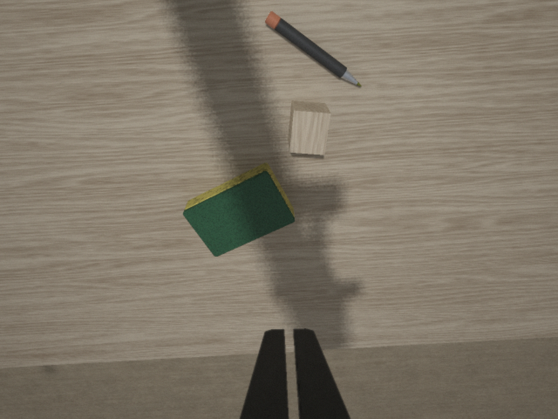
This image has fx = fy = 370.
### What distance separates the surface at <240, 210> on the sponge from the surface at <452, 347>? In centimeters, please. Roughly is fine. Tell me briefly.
Estimated: 141 cm.

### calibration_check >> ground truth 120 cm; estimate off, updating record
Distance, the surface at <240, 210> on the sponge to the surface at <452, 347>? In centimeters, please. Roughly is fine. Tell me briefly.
According to the information above, 120 cm.

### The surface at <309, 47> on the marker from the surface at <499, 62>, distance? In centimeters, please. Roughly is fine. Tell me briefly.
It comes to 16 cm.

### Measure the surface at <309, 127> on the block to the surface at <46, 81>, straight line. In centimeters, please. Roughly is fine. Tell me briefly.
I get 23 cm.

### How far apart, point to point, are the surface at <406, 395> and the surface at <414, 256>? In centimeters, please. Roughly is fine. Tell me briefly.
It comes to 121 cm.

